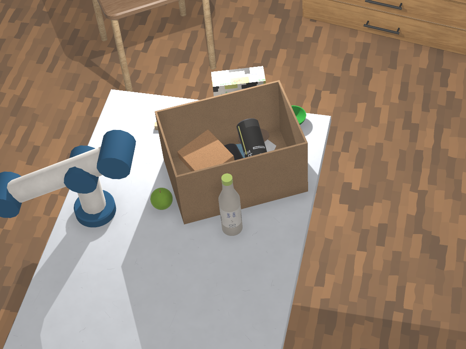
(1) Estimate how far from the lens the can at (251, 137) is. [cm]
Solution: Approx. 270 centimeters.
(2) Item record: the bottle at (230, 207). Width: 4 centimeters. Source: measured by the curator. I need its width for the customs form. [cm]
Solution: 4 centimeters.
